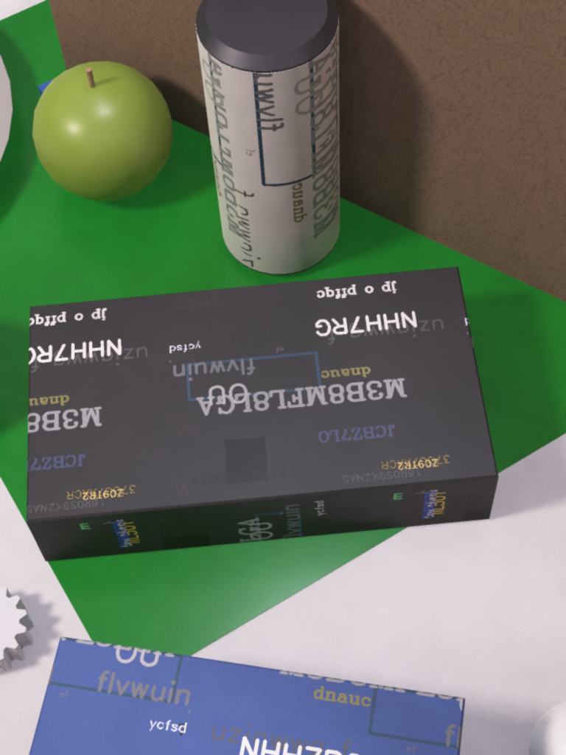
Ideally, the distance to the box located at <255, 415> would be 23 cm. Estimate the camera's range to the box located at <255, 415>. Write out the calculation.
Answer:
True size ≈ 10.3 cm
Endpoints: (242, 287), (266, 540)
Apparent size = √((266 - 242)² + (540 - 287)²) = 254 px
Focal length ≈ 1310 px
Depth = focal length × true size / apparent size = 1310 × 10.3 / 254 = 53.1 cm
